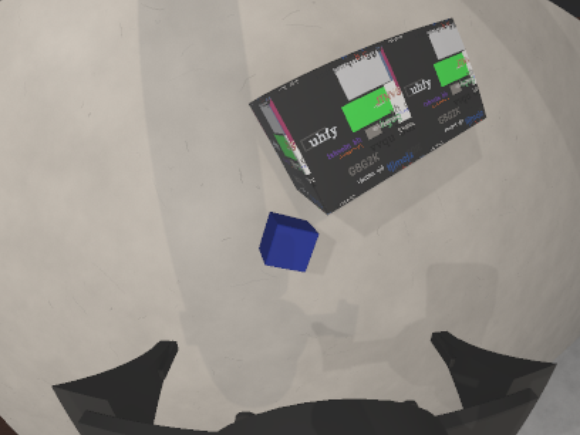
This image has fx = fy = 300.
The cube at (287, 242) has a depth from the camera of 21.3cm.
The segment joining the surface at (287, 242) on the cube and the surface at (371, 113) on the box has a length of 10.5cm.
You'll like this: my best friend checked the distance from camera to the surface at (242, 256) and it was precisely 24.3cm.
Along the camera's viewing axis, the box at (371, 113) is 15.9cm out.
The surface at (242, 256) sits 24.3cm from the camera.
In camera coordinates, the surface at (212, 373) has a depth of 27.4cm.
